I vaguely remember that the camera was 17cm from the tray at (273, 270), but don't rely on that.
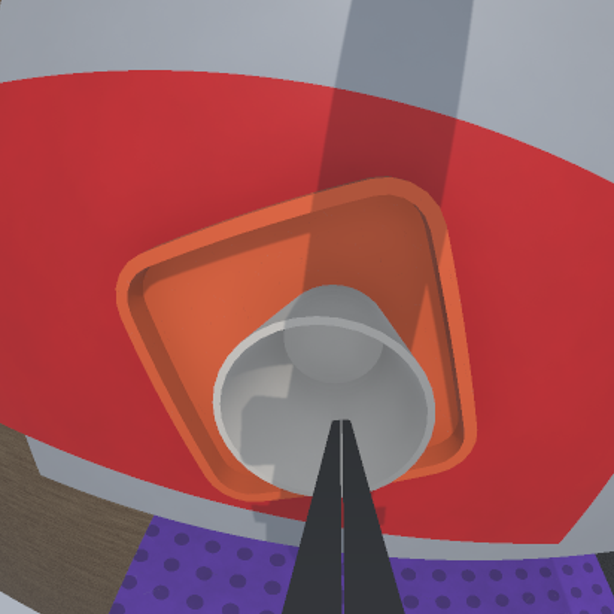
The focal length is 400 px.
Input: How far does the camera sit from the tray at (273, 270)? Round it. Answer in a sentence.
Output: The camera is 20cm from the tray at (273, 270).
